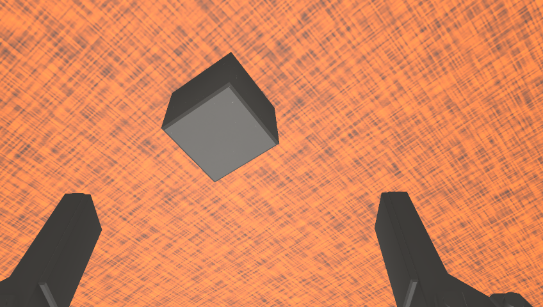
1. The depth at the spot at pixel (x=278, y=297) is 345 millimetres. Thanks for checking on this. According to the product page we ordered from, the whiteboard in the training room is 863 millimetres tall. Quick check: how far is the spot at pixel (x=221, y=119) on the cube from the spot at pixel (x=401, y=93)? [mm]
Roughly 110 millimetres
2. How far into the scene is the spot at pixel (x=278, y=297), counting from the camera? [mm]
345 millimetres
